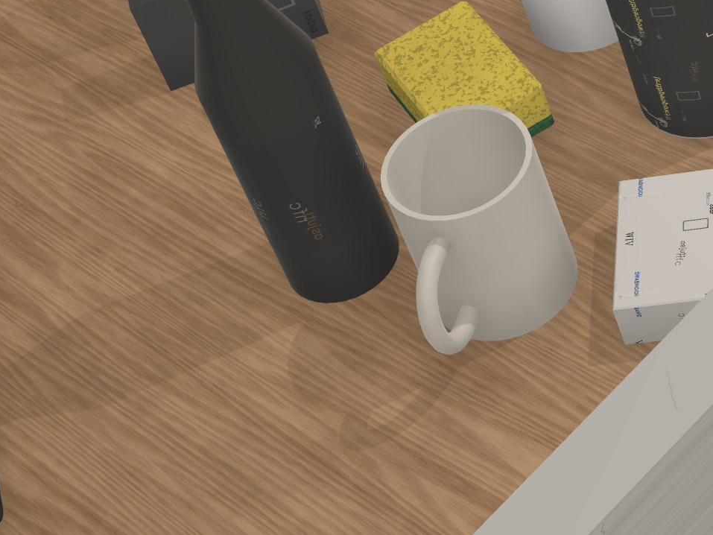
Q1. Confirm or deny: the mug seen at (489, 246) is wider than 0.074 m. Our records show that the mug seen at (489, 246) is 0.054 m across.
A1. No.

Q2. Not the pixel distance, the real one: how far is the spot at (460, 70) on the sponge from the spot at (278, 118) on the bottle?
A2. 0.122 m.

